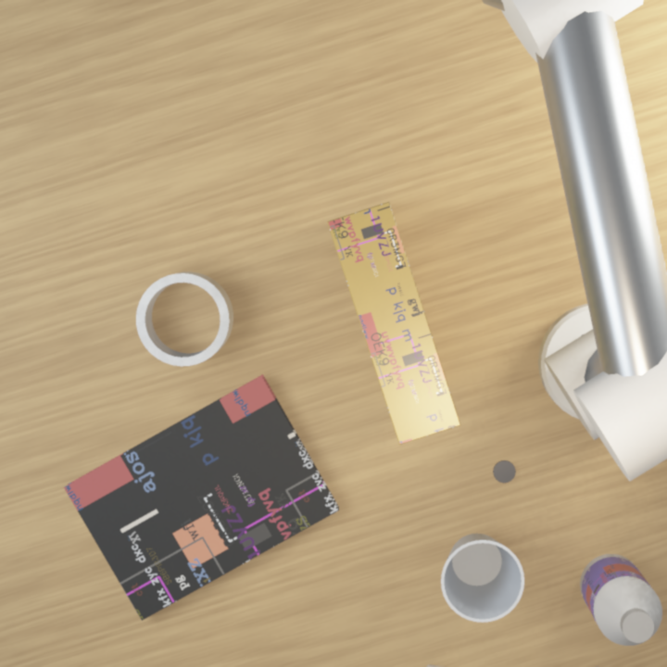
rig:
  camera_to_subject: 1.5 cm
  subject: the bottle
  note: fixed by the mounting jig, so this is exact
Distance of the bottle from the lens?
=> Roughly 1.52 m. The 1.5 cm figure must have the wrong number or unit.
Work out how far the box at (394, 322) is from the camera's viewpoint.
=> 1.34 m
